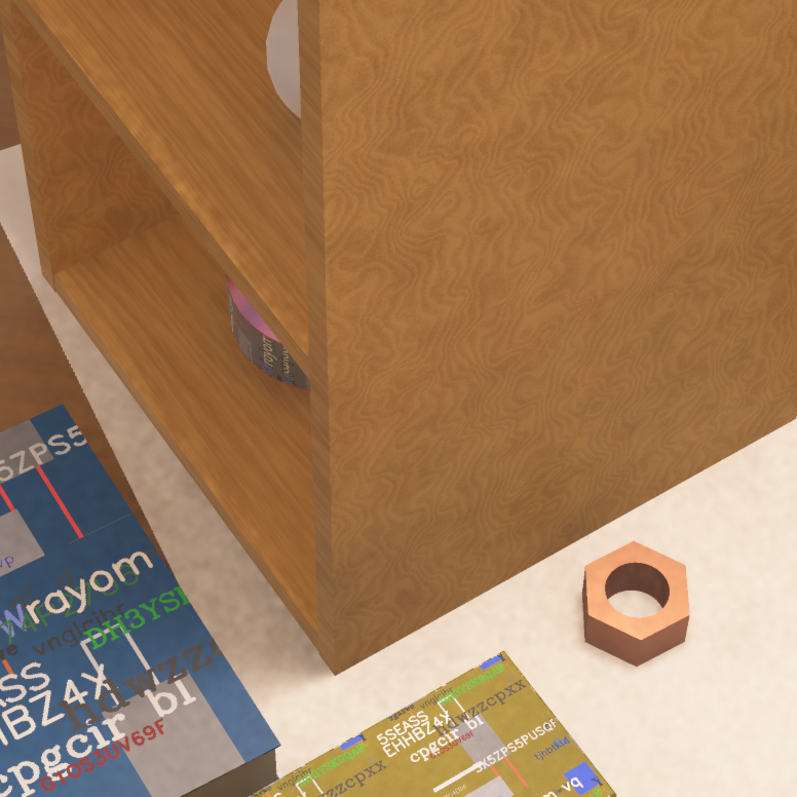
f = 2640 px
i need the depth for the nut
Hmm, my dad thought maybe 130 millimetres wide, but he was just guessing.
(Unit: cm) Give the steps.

True size ≈ 4.0 cm
Edge pixels: (582, 606), (688, 600)
Size in the image = sqrt((688 - 582)^2 + (606 - 600)^2) = 106 px
Distance from the camera = focal length * true size / size in the image = 2640 * 4.0 / 106 = 99.6 cm
